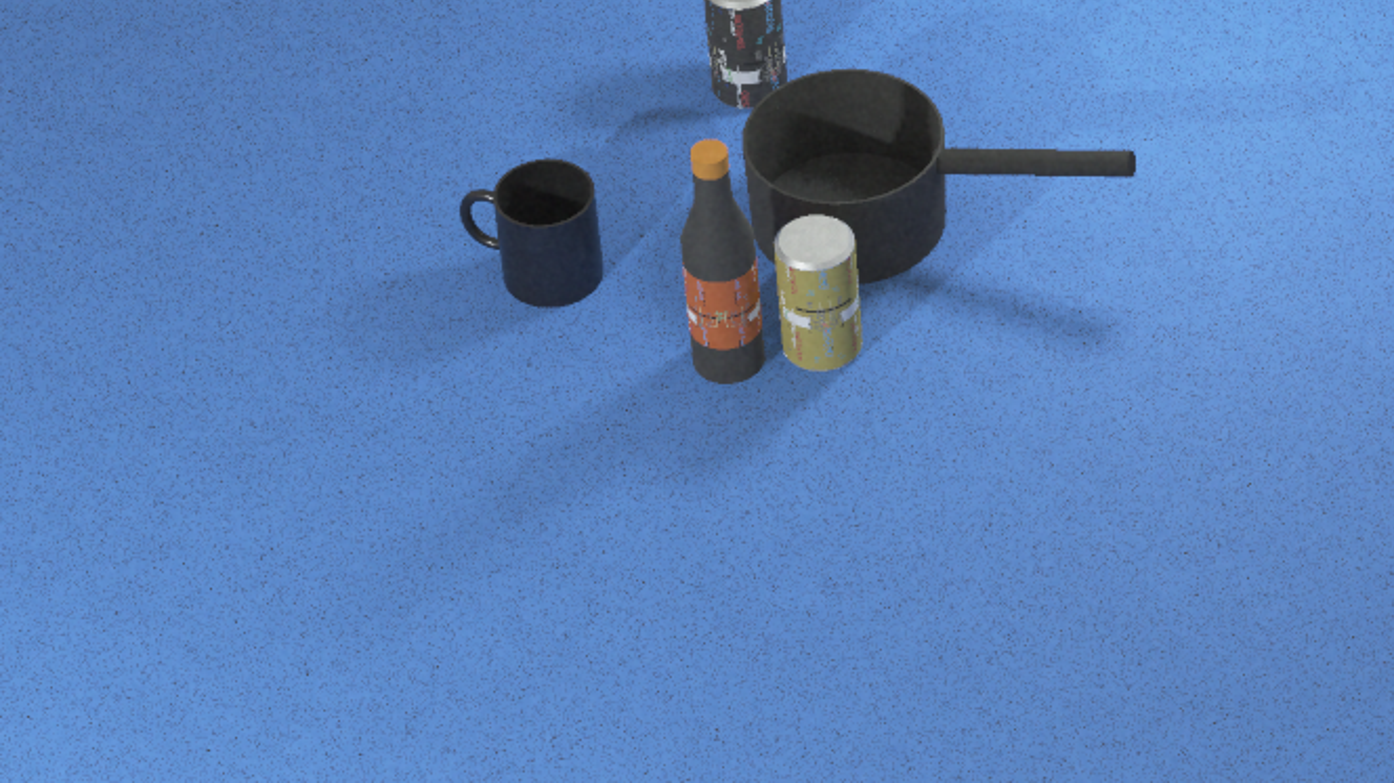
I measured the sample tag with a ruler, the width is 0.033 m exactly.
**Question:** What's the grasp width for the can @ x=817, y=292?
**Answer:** ~0.06 m

